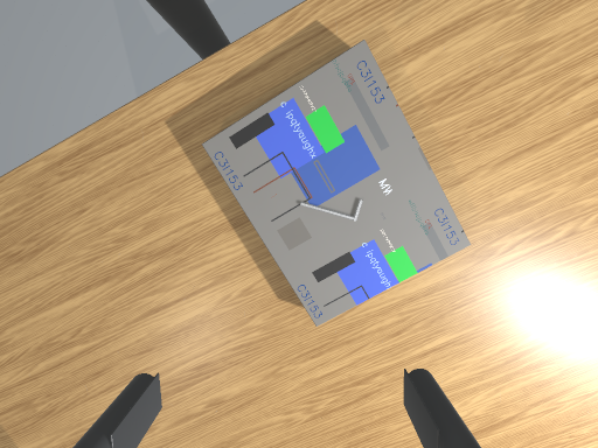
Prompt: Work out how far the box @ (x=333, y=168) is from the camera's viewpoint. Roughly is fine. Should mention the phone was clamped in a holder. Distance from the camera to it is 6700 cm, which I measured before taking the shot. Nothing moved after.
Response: About 31 cm, going by the photo. Is 6700 cm a typo?

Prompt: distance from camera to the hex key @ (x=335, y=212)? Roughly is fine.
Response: 32 cm.

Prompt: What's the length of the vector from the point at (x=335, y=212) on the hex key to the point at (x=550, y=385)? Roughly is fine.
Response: 37 cm.

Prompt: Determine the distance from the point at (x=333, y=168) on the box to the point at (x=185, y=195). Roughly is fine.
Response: 18 cm.

